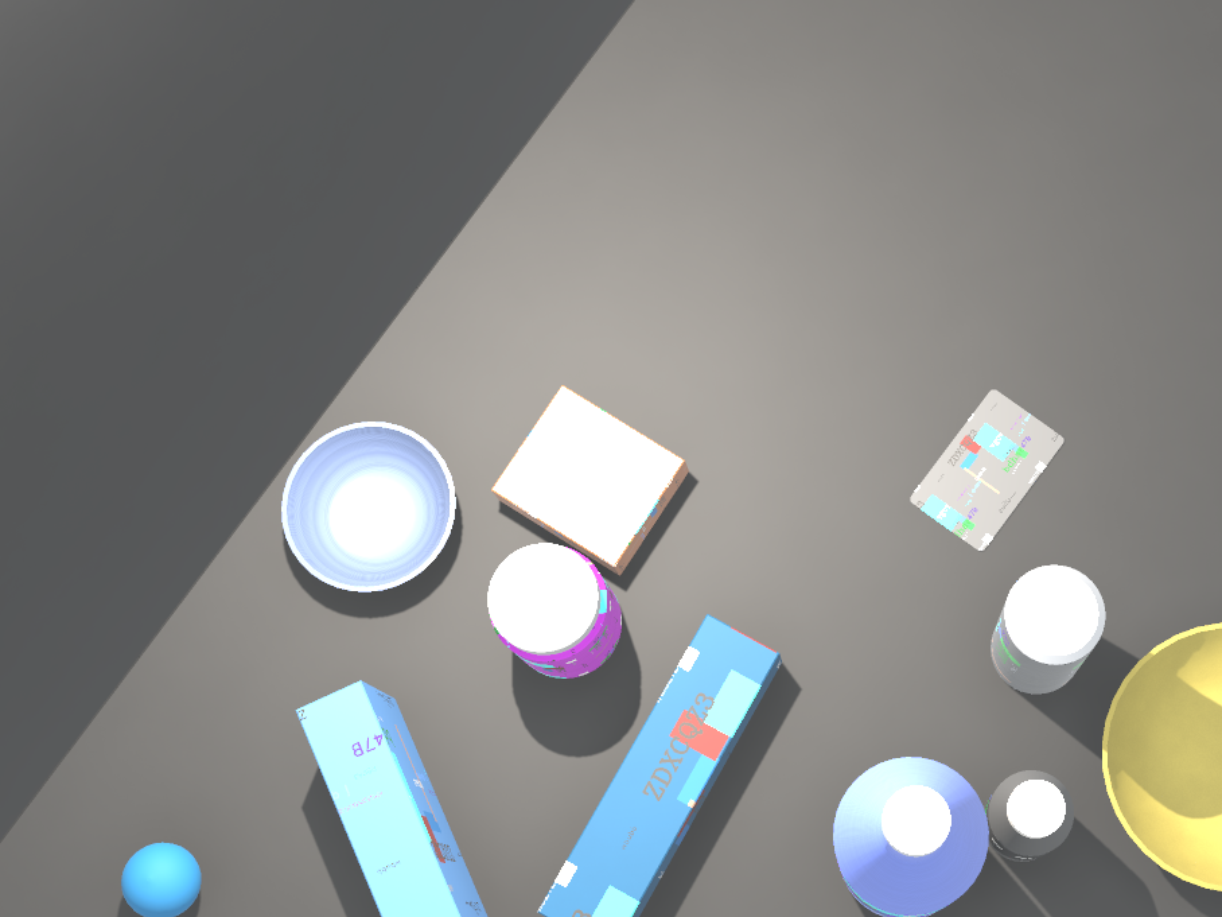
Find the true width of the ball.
0.042 m

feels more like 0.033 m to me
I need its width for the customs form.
0.042 m

